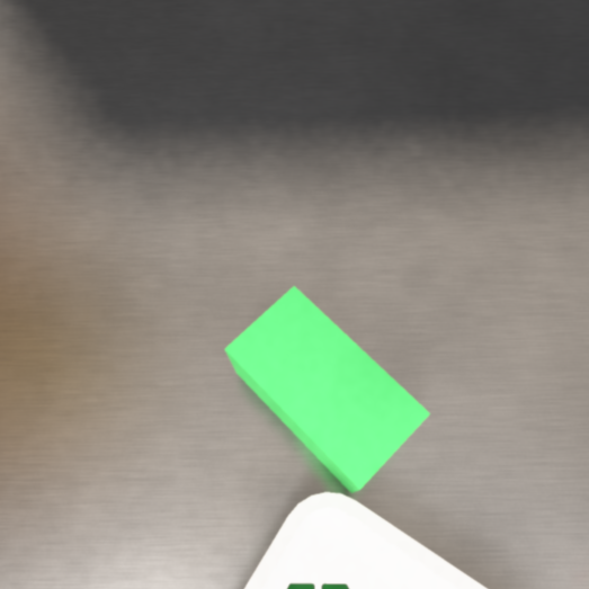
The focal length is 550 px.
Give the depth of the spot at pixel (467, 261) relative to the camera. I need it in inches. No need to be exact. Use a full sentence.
The range from the camera to the spot at pixel (467, 261) is 11 inches.

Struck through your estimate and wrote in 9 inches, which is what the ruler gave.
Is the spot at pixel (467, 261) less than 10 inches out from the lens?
Yep.

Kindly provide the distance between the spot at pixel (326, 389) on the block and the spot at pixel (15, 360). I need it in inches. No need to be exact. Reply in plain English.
Straight-line distance, the spot at pixel (326, 389) on the block to the spot at pixel (15, 360): 5 inches.

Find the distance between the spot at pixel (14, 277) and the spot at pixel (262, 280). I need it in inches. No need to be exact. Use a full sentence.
The 3D distance between the spot at pixel (14, 277) and the spot at pixel (262, 280) comes to 4 inches.

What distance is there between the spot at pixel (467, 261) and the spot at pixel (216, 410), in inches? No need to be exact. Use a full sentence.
The vector from the spot at pixel (467, 261) to the spot at pixel (216, 410) has a length of 5 inches.

